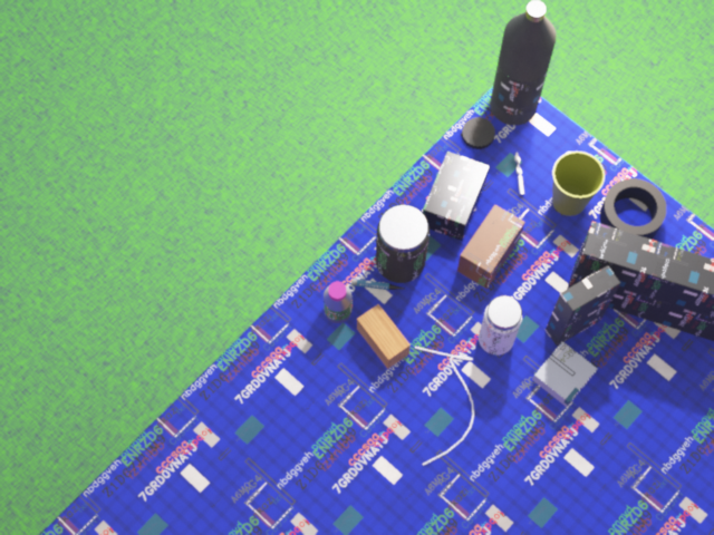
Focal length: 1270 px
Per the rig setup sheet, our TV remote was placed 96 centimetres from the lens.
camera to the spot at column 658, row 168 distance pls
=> About 306 centimetres.
